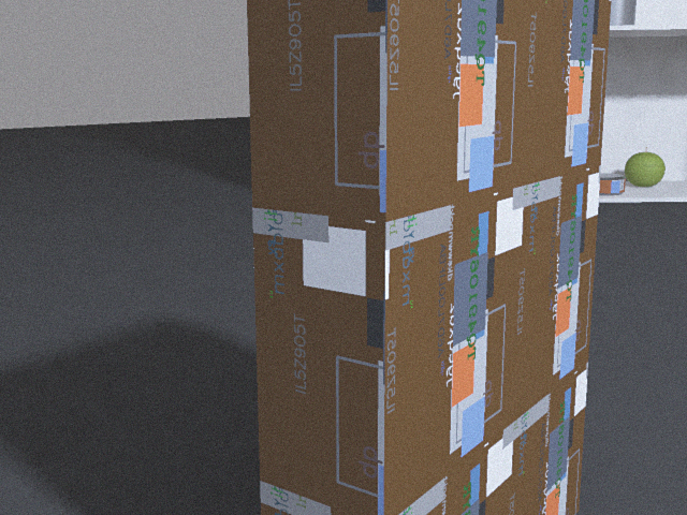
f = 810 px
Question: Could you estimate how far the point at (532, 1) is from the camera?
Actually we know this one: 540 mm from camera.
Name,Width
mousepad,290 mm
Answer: 540 mm

